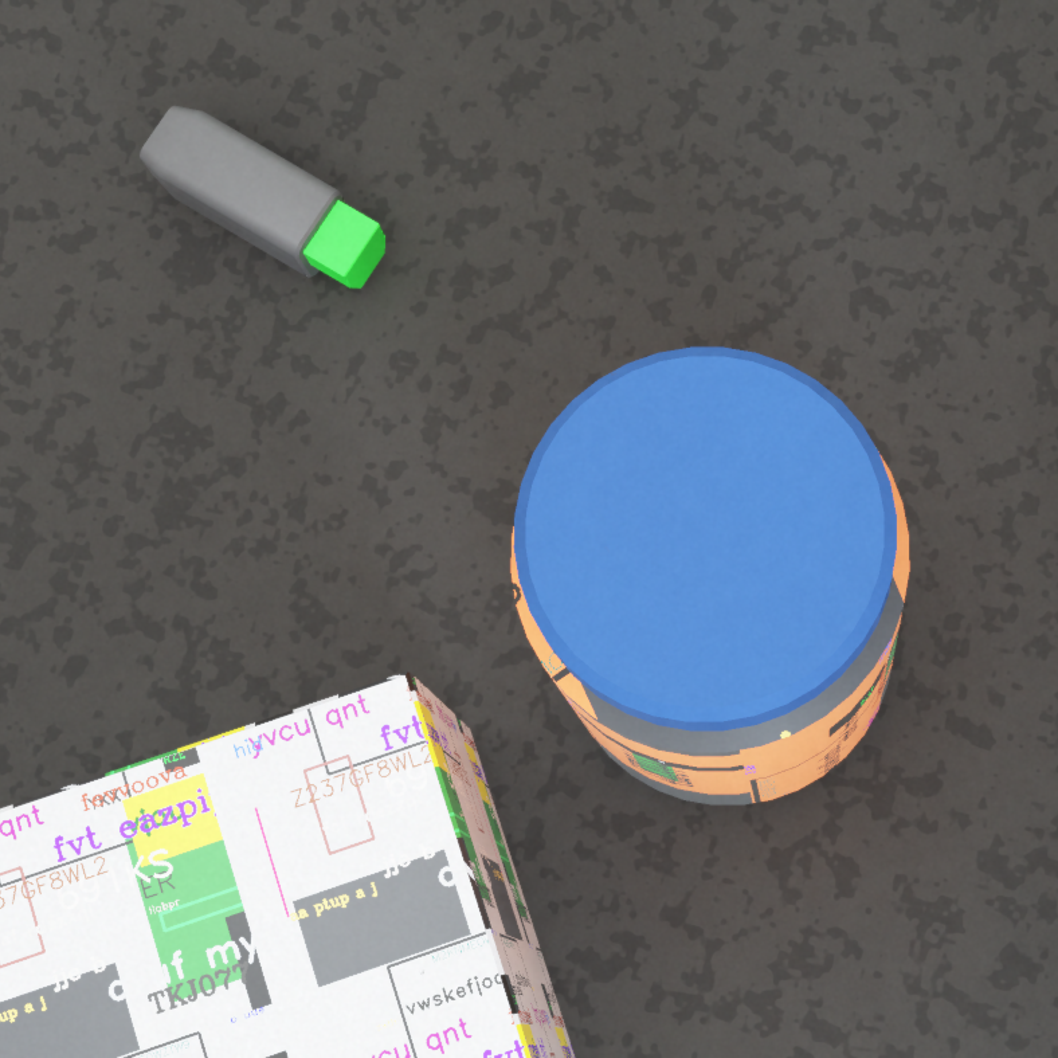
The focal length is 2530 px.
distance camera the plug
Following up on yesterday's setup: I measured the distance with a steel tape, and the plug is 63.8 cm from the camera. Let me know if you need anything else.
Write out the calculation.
Depth = 63.8 cm (given)
Answer: 63.8 cm
